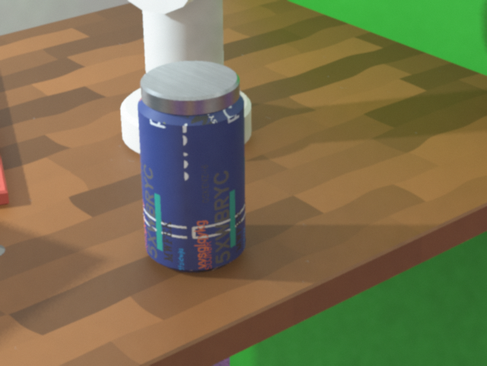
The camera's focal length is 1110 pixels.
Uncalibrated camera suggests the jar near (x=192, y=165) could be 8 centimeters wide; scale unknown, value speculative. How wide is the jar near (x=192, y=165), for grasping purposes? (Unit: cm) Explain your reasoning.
Depth ≈ 83.5 cm
Opposite edges: (140, 167), (244, 165)
Size in the image = √((244 − 140)² + (167 − 165)²) = 104 px
True size = depth × size in the image / focal length = 83.5 × 104 / 1110 = 7.8 cm
